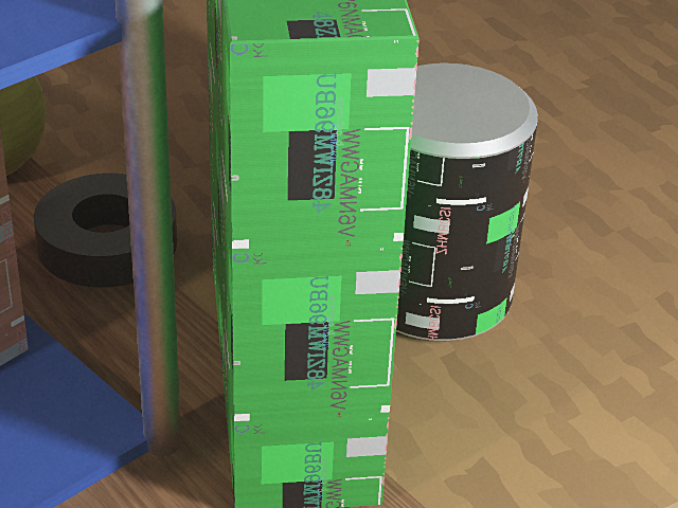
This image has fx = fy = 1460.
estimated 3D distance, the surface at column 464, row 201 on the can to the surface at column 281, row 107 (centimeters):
17
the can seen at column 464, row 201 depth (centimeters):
62.1
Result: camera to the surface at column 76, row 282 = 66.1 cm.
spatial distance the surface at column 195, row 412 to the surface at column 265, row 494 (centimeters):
6.4
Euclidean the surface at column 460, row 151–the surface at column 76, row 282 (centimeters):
19.5
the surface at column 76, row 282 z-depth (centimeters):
66.1
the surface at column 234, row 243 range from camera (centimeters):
47.5
